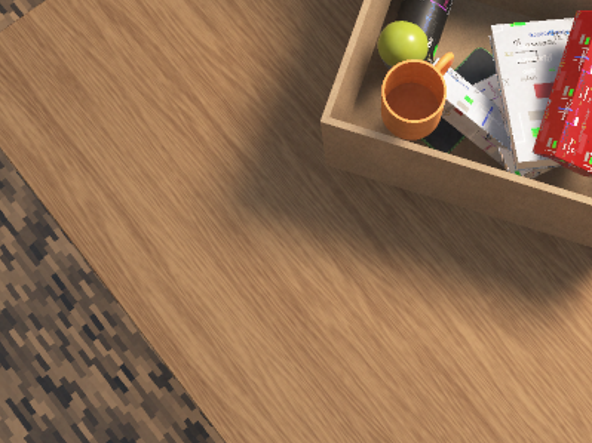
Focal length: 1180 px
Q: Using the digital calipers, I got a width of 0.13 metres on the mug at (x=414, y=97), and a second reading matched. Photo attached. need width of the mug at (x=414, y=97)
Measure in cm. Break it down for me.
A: Actual size ≈ 13.0 cm (given)
Answer: 13.0 cm
